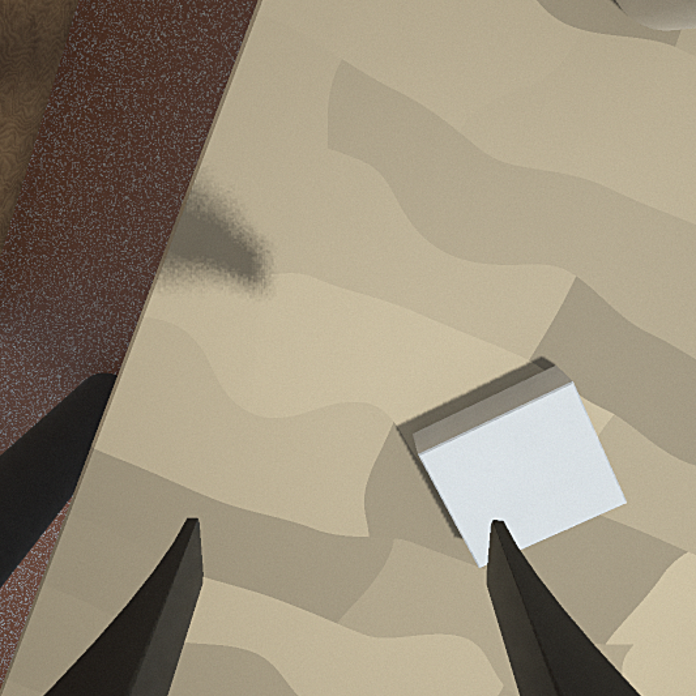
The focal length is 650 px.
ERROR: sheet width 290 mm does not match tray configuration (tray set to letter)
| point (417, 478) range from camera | 324 mm |
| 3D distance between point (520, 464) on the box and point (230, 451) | 137 mm |
